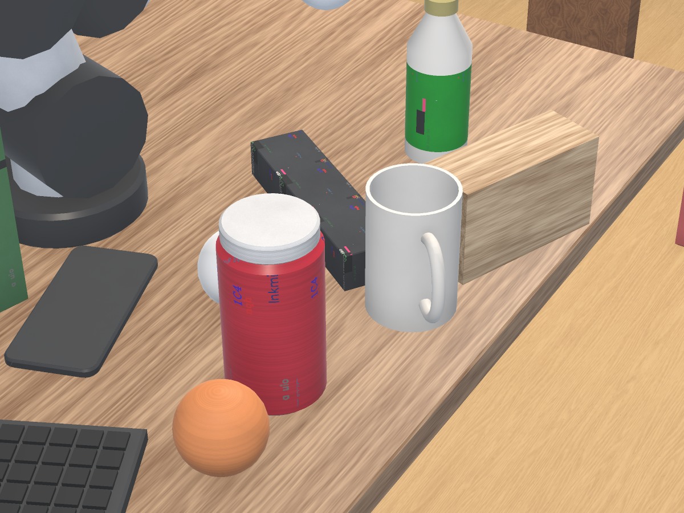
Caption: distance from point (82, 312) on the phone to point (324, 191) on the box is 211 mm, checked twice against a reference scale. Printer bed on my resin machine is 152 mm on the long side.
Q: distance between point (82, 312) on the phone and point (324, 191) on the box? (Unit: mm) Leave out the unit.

211

